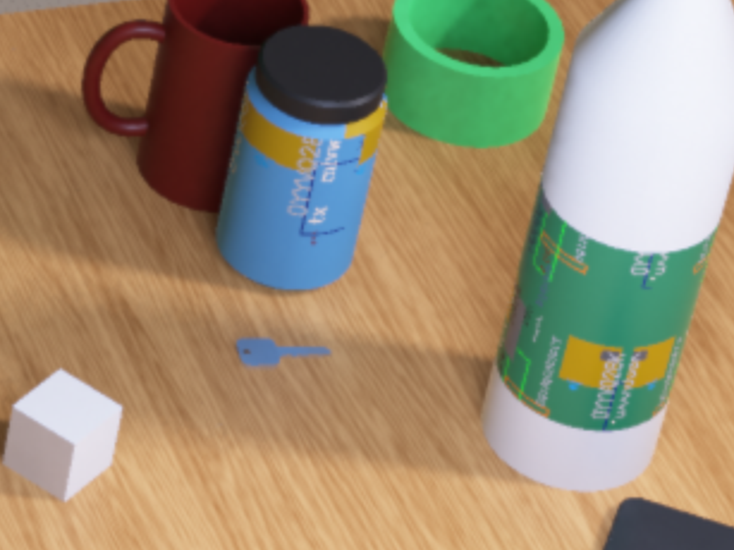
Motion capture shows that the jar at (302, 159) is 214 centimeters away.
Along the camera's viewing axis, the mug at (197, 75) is 218 centimeters out.
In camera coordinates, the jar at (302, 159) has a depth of 214 centimeters.
